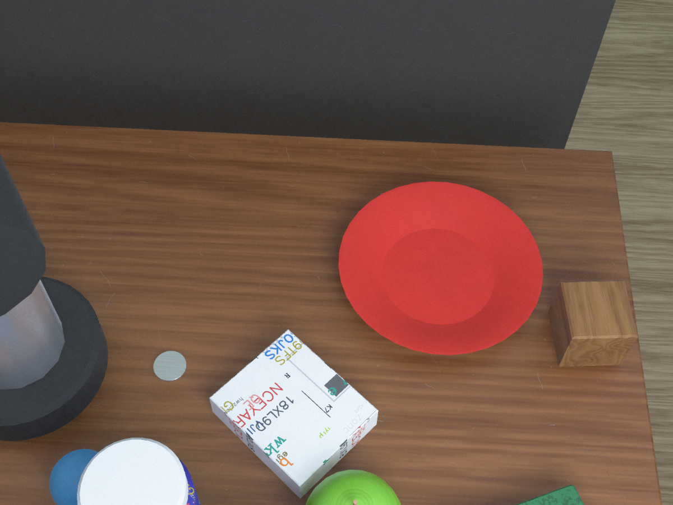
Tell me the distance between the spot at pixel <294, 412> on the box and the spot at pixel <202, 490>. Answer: ~8.2cm
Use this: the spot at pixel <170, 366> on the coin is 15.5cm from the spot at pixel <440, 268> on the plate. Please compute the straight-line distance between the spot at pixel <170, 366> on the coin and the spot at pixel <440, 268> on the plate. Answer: 15.5cm
